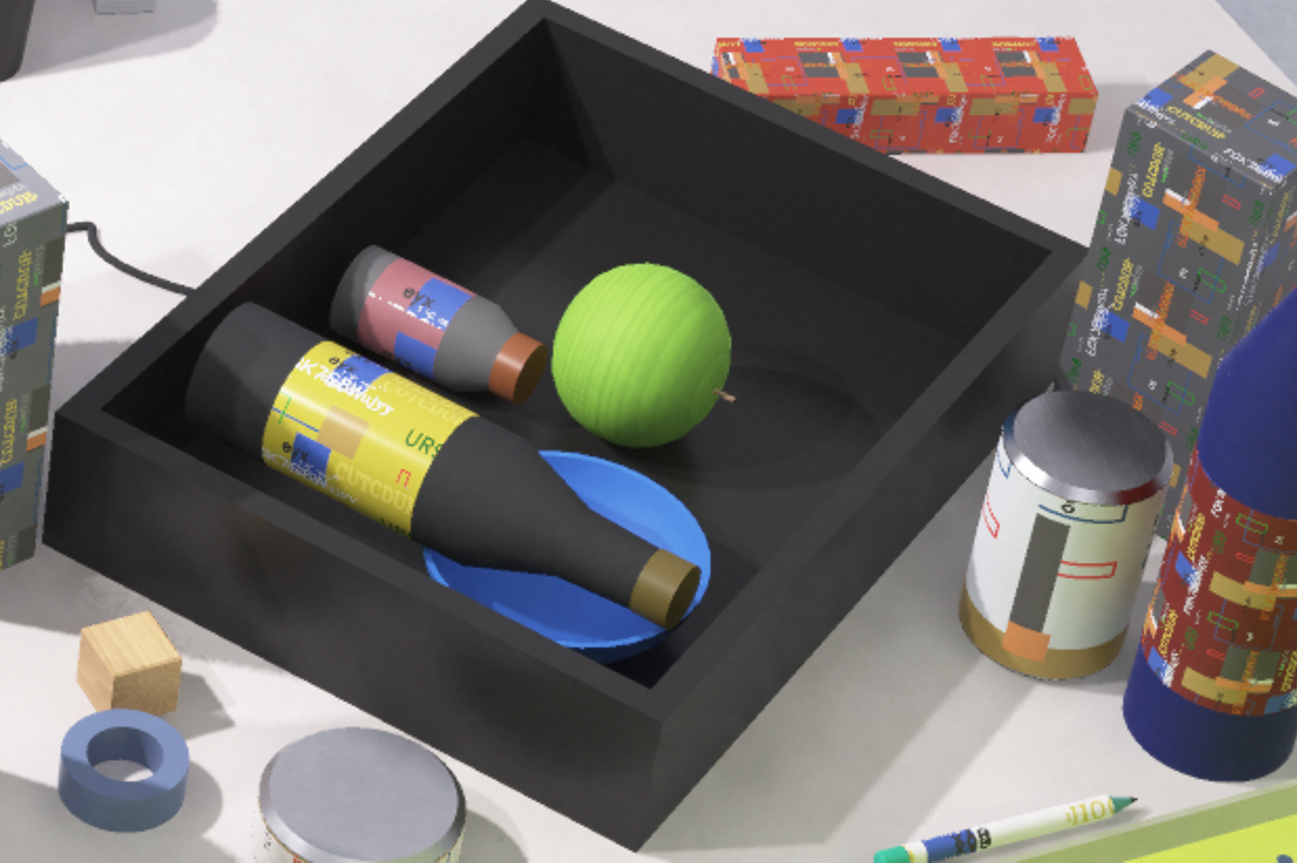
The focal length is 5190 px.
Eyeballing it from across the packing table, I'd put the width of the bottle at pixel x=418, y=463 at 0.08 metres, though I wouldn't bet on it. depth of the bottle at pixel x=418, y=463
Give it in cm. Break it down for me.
Real size ~ 5.8 cm
Edges: (415, 540), (477, 416)
Apparent size = sqrt((477 - 415)**2 + (540 - 416)**2) = 139 px
Depth = focal length * real size / apparent size = 5190 * 5.8 / 139 = 216.6 cm
